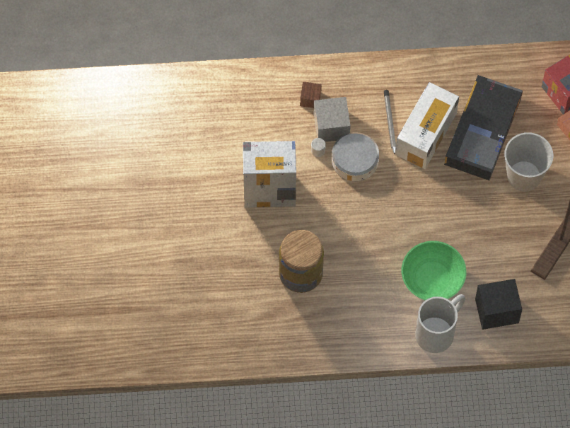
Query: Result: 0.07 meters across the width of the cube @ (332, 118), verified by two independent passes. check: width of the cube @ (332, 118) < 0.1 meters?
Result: yep
